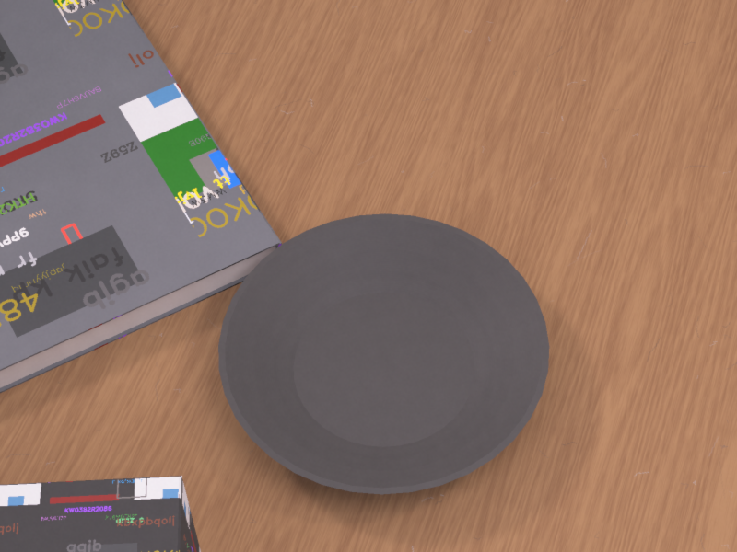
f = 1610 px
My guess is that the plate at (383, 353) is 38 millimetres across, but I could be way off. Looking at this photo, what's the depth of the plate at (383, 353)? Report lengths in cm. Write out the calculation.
Actual size ≈ 14.7 cm
Edge pixels: (218, 353), (548, 353)
Apparent size = 548 - 218 = 330 px
Distance = focal length × actual size / apparent size = 1610 × 14.7 / 330 = 71.7 cm
